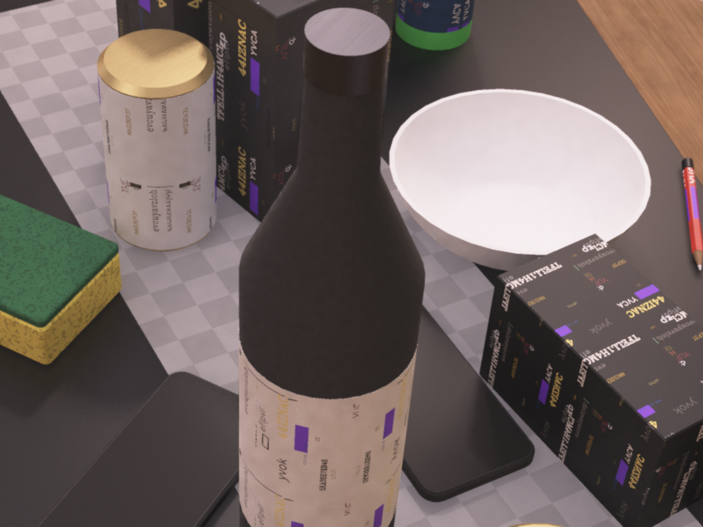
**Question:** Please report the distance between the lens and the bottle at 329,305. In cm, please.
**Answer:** 52.4 centimetres.

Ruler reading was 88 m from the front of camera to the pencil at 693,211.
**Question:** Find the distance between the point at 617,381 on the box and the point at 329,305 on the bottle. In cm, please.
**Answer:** 20.3 centimetres.

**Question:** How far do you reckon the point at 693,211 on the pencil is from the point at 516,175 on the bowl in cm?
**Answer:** 11.4 centimetres.

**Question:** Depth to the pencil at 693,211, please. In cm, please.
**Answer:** 88 m can't be right. It looks like about 87.7 centimetres.

